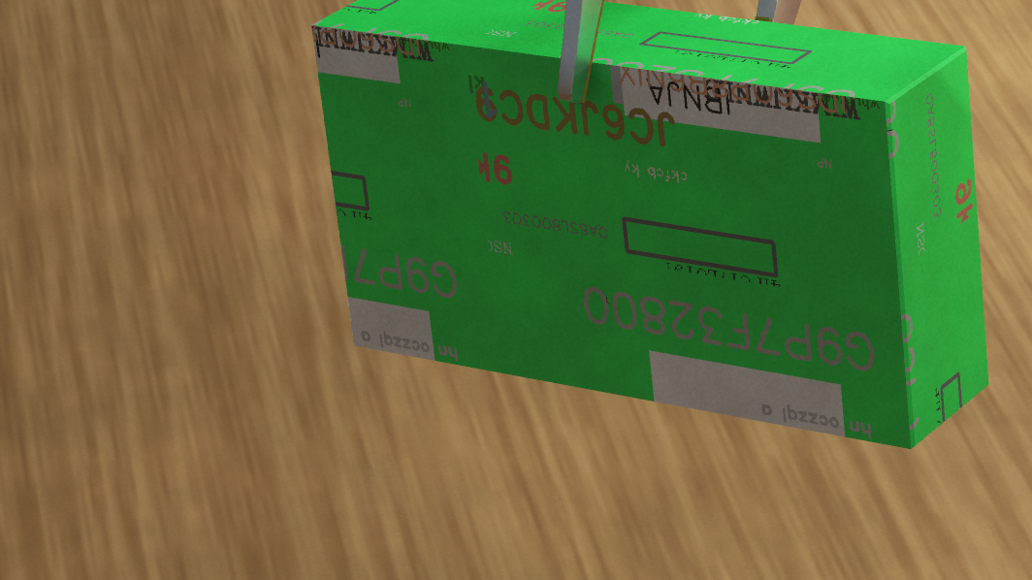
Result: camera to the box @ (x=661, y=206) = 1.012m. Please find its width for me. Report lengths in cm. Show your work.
Distance from the camera ~ 101.2 cm (as stated)
Opposite edges: (626, 396), (673, 10)
Span in pixels = sqrt((673 - 626)**2 + (396 - 10)**2) = 389 px
Focal length ~ 4010 px
Physical span = distance from the camera * span in pixels / focal length = 101.2 * 389 / 4010 = 9.8 cm
